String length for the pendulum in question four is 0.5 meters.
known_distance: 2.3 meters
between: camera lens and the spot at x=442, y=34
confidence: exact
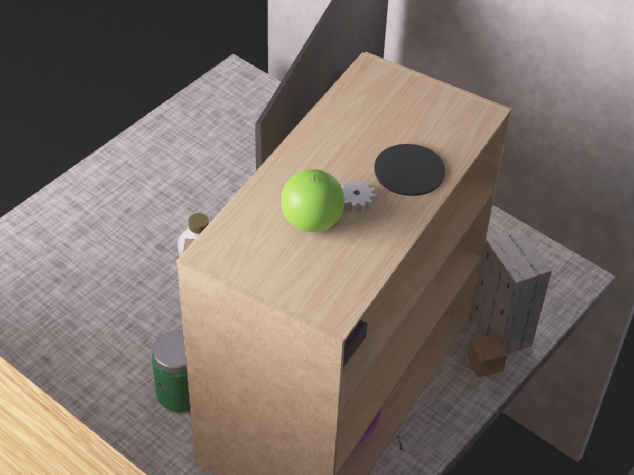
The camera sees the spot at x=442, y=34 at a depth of 2.3 meters.
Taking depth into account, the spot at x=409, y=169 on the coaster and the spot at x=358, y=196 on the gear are 0.1 meters apart.
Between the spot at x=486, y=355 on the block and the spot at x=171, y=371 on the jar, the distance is 0.5 meters.
